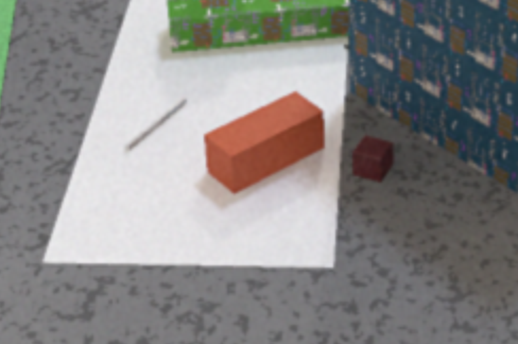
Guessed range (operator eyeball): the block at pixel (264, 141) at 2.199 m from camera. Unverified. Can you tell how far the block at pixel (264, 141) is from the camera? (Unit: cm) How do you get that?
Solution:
Physical size ≈ 5.3 cm
Edges: (251, 112), (279, 169)
Apparent size = √((279 - 251)² + (169 - 112)²) = 64 px
Focal length ≈ 1290 px
Distance from the camera = focal length × physical size / apparent size = 1290 × 5.3 / 64 = 106.8 cm
